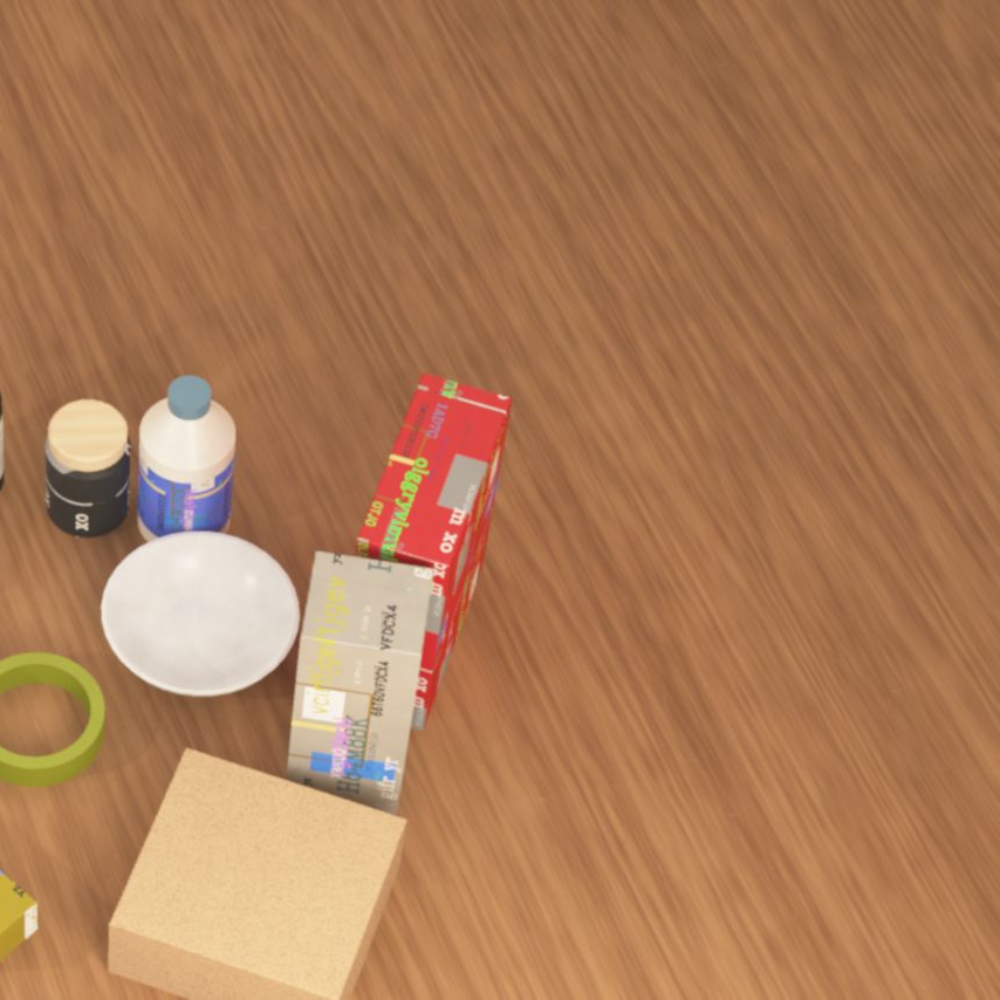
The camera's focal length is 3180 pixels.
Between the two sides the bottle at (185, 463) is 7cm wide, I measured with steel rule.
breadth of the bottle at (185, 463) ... 7cm.
